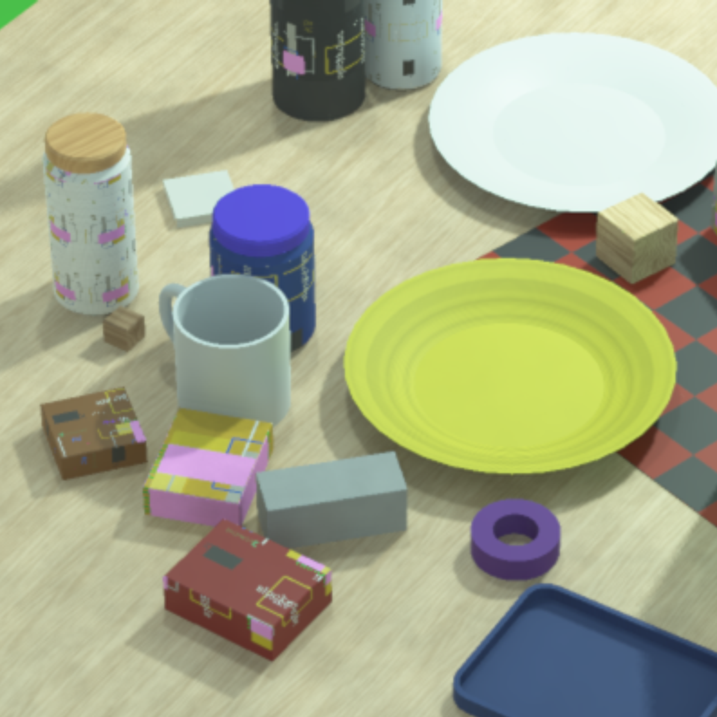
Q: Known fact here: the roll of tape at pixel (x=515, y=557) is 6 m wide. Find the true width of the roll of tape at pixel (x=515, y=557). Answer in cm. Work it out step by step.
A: 6 m can't be right, so I'll go by the picture.
Depth: about 228.4 cm
Edge pixels: (470, 540), (558, 540)
Apparent size = 558 - 470 = 88 px
Focal length: about 3330 px
True size = depth * apparent size / focal length = 228.4 * 88 / 3330 = 6.0 cm
